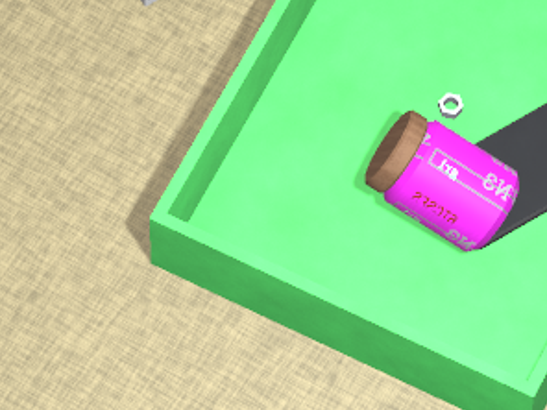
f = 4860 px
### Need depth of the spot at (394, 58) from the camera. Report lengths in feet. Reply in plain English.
It's about 12 feet away.

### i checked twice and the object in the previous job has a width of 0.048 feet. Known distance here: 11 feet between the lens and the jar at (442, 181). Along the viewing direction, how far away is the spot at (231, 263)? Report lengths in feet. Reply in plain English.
The depth is 11 feet.

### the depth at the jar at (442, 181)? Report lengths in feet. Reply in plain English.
The depth is 11 feet.

